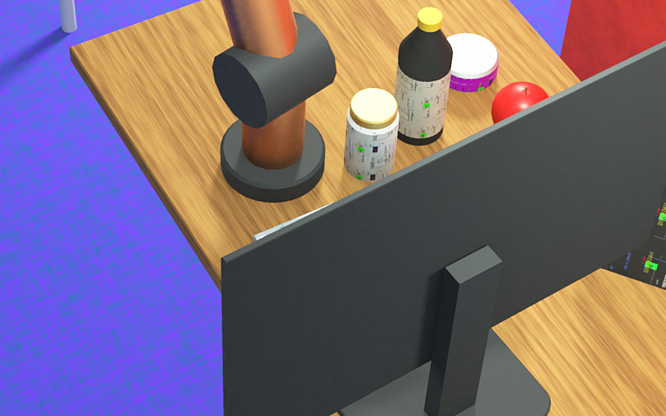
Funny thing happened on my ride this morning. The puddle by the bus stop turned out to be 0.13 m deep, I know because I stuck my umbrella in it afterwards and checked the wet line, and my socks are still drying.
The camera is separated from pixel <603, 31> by 2.82 m.
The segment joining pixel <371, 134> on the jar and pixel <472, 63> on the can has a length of 0.24 m.
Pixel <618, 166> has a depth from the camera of 1.82 m.
